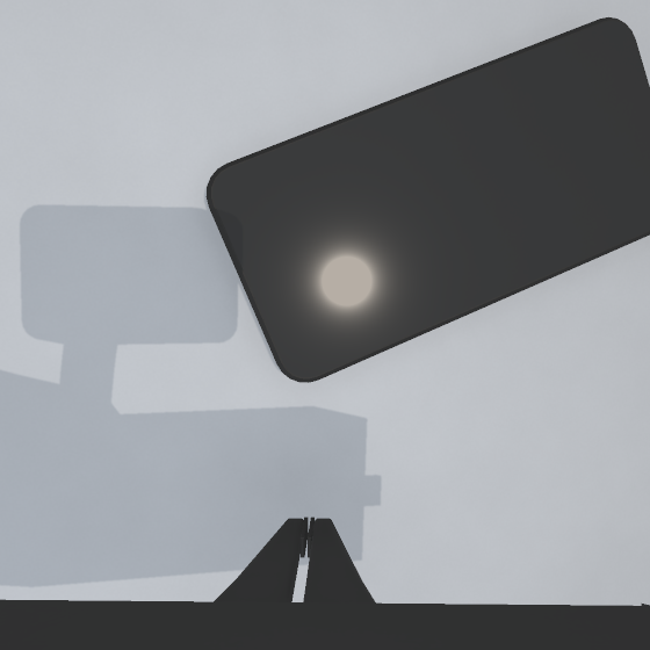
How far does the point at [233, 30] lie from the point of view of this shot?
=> 14.5 centimetres
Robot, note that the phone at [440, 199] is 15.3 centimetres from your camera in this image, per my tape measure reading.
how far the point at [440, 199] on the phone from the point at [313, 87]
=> 5.3 centimetres
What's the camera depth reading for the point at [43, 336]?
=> 14.9 centimetres
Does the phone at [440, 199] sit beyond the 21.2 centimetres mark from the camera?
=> Nope
